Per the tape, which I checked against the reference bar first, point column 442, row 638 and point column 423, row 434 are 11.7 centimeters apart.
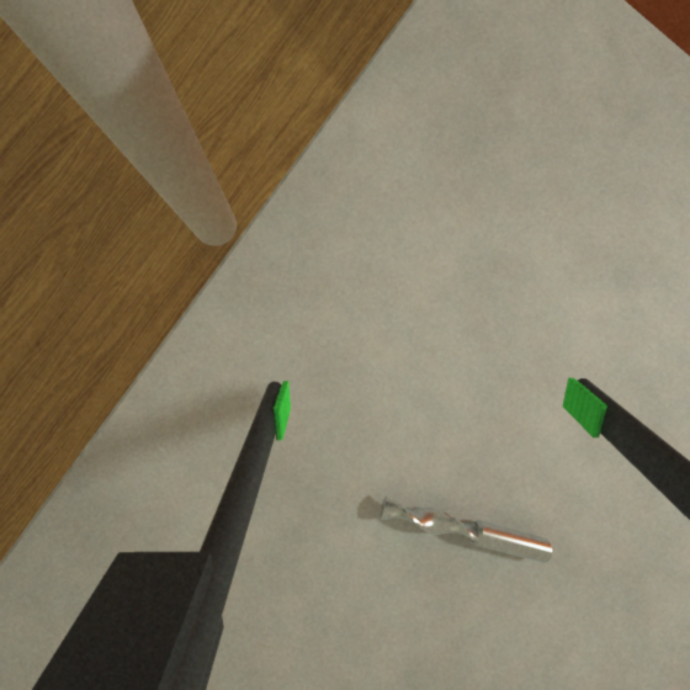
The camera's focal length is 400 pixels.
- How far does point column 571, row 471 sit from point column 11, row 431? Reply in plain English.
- Going straight from point column 11, row 431 to point column 571, row 471 covers 106.3 centimeters.
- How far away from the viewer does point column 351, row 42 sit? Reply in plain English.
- The distance between the lens and point column 351, row 42 is 95.9 centimeters.
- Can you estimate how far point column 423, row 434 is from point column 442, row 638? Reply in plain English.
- The direct distance between point column 442, row 638 and point column 423, row 434 works out to 11.7 centimeters.
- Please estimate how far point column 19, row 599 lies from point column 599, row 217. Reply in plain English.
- Going straight from point column 19, row 599 to point column 599, row 217 covers 38.3 centimeters.
